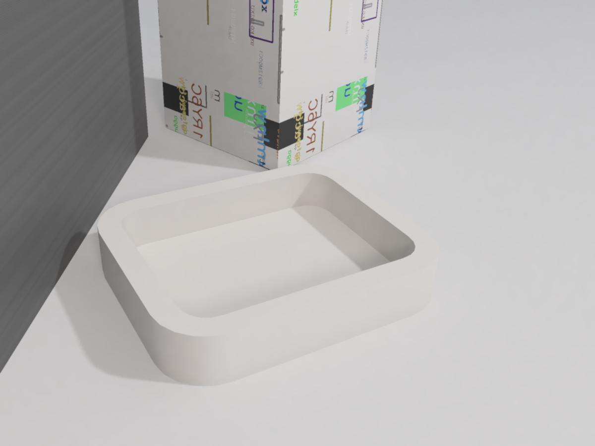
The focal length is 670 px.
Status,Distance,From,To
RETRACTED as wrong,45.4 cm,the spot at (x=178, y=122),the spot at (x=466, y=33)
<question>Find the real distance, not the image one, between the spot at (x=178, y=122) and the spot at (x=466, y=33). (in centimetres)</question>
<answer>Approximately 27.4 cm.</answer>
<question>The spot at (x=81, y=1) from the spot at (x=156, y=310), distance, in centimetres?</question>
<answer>Approximately 10.7 cm.</answer>
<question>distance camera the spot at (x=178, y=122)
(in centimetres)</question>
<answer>Approximately 30.9 cm.</answer>
